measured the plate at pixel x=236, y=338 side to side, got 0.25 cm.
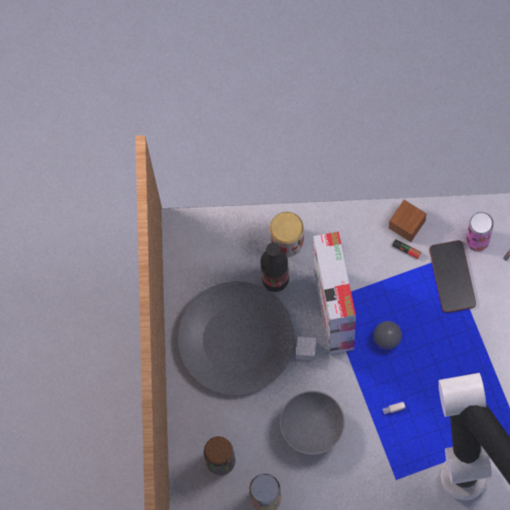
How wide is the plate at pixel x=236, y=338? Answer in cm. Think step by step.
0.25 cm can't be right, so I'll go by the picture.
Depth ≈ 501.6 cm
Edge pixels: (195, 378), (276, 298)
Apparent size = √((276 - 195)² + (378 - 298)²) = 114 px
Focal length ≈ 2280 px
Real size = depth × apparent size / focal length = 501.6 × 114 / 2280 = 25.1 cm
